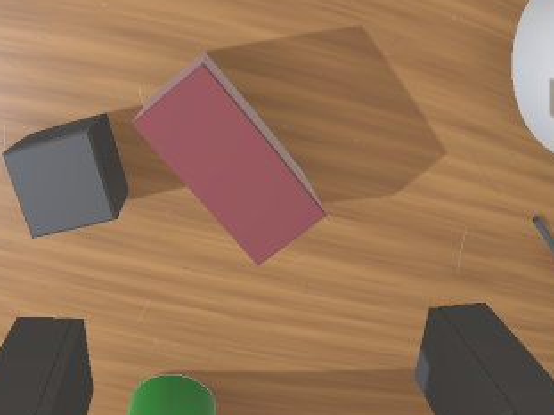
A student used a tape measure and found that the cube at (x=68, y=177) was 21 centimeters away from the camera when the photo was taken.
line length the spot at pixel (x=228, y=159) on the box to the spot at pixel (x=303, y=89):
7.7 centimeters.
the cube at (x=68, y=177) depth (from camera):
21 centimeters.
